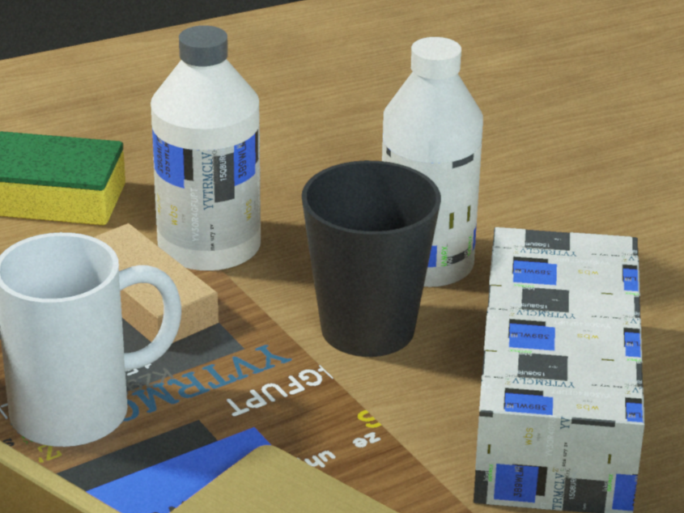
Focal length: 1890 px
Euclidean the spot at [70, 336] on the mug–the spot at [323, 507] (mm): 165
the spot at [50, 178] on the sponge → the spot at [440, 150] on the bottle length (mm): 270
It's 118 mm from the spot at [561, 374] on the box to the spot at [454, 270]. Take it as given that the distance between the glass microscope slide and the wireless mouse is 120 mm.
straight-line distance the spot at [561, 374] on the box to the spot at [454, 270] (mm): 118
